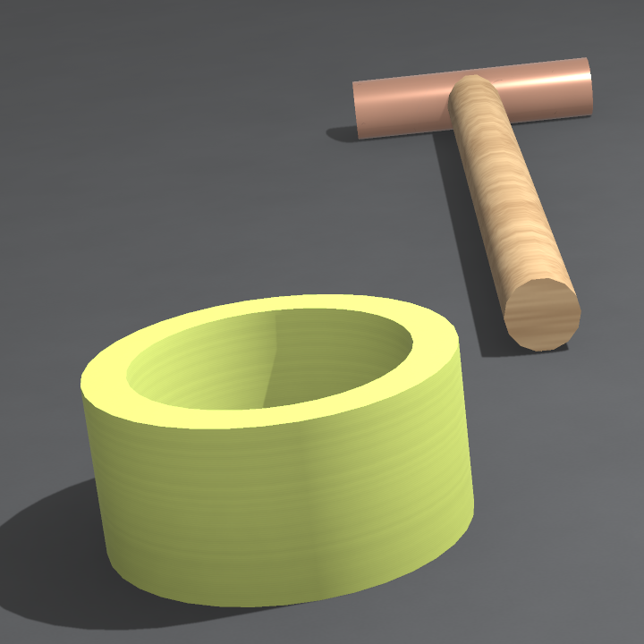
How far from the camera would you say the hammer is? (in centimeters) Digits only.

77.6

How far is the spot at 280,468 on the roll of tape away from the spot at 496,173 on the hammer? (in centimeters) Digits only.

30.4

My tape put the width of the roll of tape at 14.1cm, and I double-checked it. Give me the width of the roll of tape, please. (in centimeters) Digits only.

14.1

